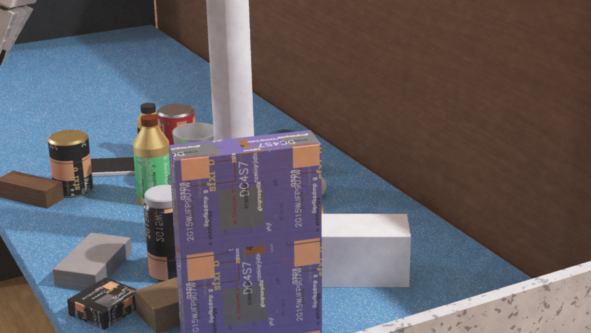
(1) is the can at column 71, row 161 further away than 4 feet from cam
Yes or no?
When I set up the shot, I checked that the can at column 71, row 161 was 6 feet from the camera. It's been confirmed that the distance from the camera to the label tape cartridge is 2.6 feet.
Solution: yes
